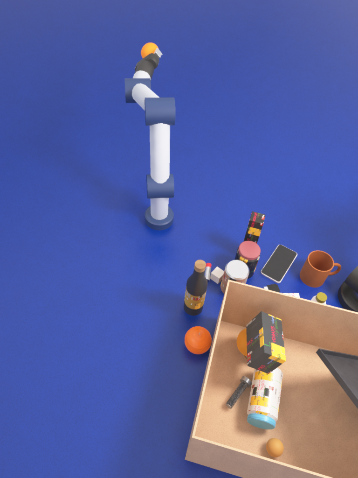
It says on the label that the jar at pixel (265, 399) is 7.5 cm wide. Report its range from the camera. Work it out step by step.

Real size ~ 7.5 cm, as given
Opposite edges: (250, 395), (279, 399)
Apparent size = sqrt((279 - 250)**2 + (399 - 395)**2) = 29 px
Focal length ~ 410 px
Depth = focal length * real size / apparent size = 410 * 7.5 / 29 = 106.0 cm
